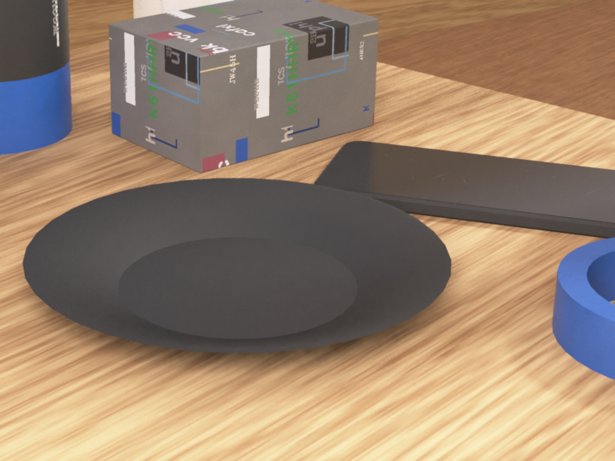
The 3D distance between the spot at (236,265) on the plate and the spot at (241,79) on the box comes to 14.7cm.
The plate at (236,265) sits 63.6cm from the camera.
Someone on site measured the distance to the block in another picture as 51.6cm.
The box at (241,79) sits 74.9cm from the camera.
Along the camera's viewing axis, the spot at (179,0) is 90.8cm out.
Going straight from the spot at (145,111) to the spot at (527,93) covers 328.5cm.
